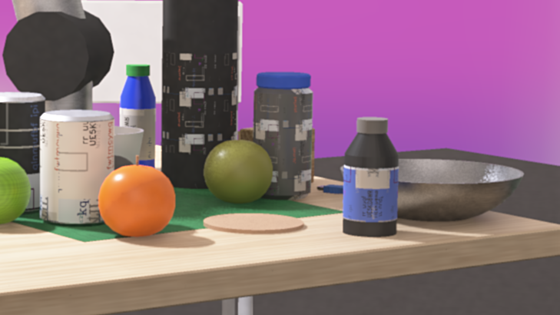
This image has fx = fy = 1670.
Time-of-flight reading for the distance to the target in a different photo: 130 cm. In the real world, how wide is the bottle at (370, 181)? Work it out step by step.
Depth: about 162.1 cm
Edges: (343, 176), (398, 178)
Span in the image = sqrt((398 - 343)^2 + (178 - 176)^2) = 55 px
Physical span = depth * span in the image / focal length = 162.1 * 55 / 1670 = 5.3 cm
